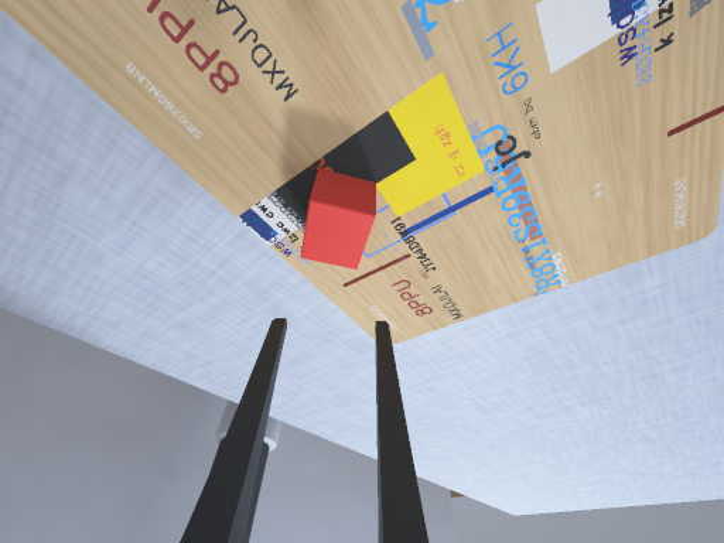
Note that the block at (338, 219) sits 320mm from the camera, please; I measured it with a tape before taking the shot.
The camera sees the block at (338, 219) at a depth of 320mm.
